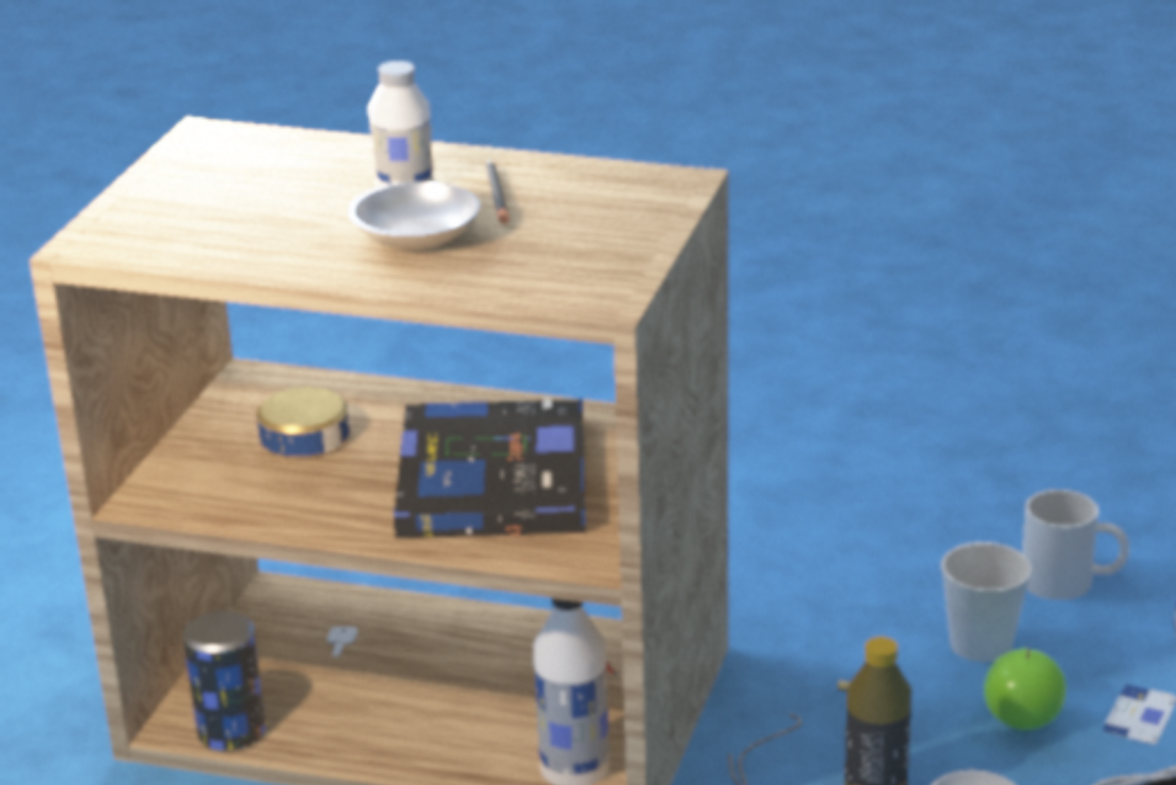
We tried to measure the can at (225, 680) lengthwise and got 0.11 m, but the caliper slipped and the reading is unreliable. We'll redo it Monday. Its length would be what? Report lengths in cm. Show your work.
Distance: about 232.0 cm
Edges: (216, 611), (233, 750)
Apparent span = sqrt((233 - 216)^2 + (750 - 611)^2) = 140 px
Focal length: about 2460 px
Real span = distance * apparent span / focal length = 232.0 * 140 / 2460 = 13.2 cm
